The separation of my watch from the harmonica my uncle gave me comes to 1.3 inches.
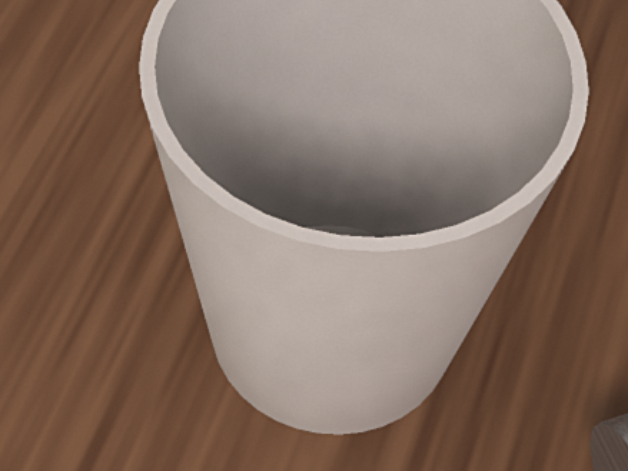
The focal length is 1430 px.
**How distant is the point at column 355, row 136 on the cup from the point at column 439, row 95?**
1.1 inches.

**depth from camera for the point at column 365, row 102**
13.4 inches.

